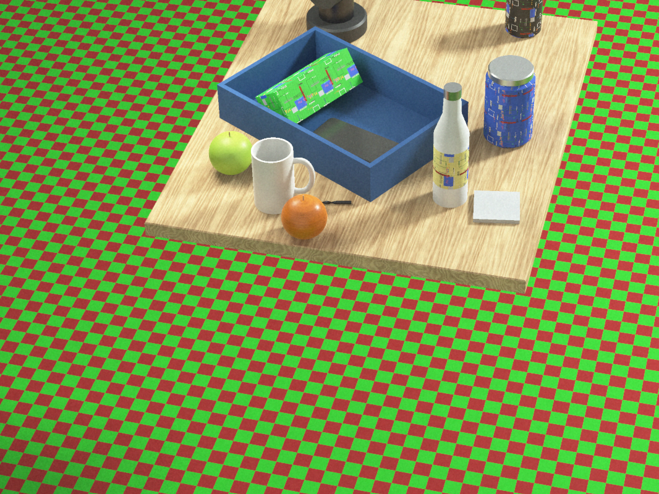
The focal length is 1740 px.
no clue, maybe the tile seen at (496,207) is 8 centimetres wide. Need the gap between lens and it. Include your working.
Real size: about 7.8 cm
Endpoints: (473, 206), (519, 207)
Apparent size = sqrt((519 - 473)^2 + (207 - 206)^2) = 46 px
Depth = focal length * real size / apparent size = 1740 * 7.8 / 46 = 295.0 cm
